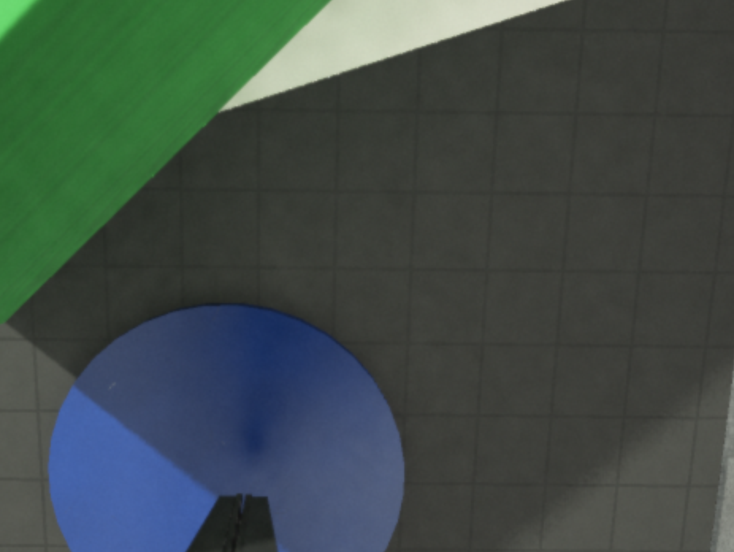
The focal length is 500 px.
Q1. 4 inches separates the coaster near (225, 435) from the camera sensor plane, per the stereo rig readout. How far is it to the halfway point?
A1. 2 inches.

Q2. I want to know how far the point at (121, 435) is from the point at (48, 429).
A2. 0.7 inches.

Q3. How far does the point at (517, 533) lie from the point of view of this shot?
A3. 4.6 inches.

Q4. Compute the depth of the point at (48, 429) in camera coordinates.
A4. 3.9 inches.

